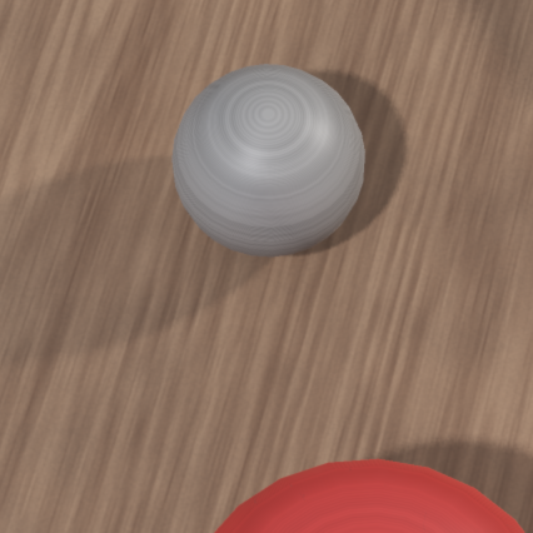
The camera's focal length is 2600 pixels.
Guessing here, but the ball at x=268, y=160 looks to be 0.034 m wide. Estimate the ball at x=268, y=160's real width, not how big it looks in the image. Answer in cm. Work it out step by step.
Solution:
Distance from the camera ≈ 52.7 cm
Endpoints: (173, 154), (363, 166)
Size in pixels = √((363 - 173)² + (166 - 154)²) = 190 px
Actual size = distance from the camera · size in pixels / focal length = 52.7 · 190 / 2600 = 3.9 cm
